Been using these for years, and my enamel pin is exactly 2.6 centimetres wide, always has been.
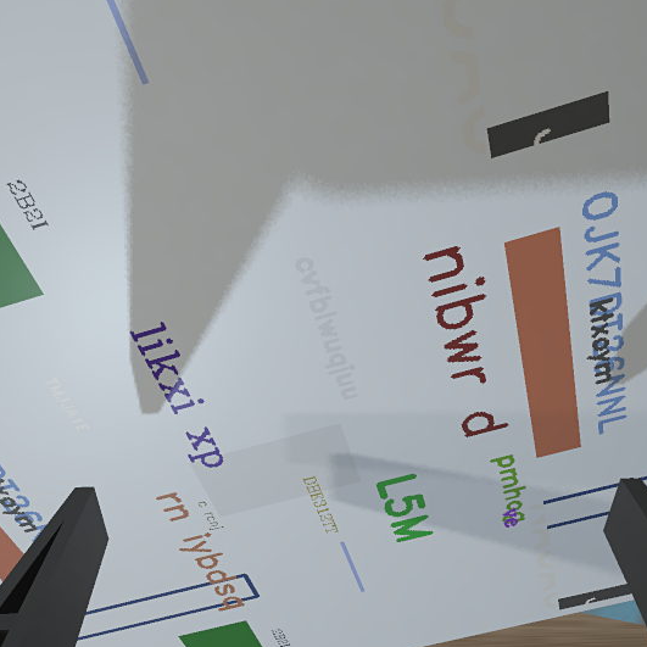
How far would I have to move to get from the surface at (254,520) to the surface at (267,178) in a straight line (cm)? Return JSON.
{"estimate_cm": 7.4}
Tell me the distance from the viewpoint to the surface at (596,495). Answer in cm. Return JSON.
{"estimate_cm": 13}
